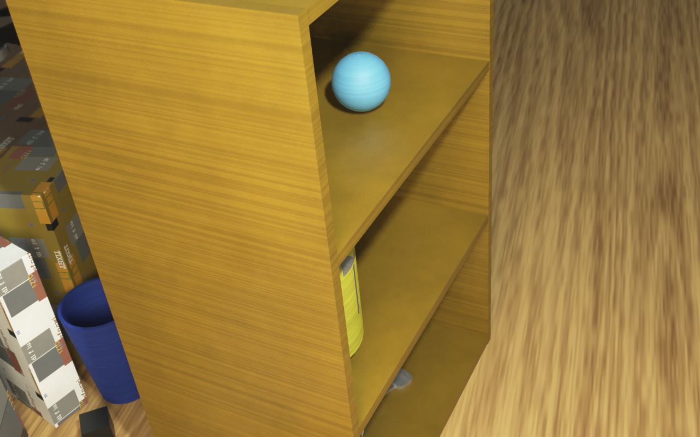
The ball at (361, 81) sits 0.561 meters from the camera.
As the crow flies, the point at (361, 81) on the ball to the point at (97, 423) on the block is 0.384 meters.
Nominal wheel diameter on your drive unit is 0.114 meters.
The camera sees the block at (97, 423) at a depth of 0.733 meters.
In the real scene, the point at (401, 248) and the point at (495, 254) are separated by 0.242 meters, point to point.
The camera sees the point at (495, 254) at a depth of 0.905 meters.
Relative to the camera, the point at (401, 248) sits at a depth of 0.69 meters.
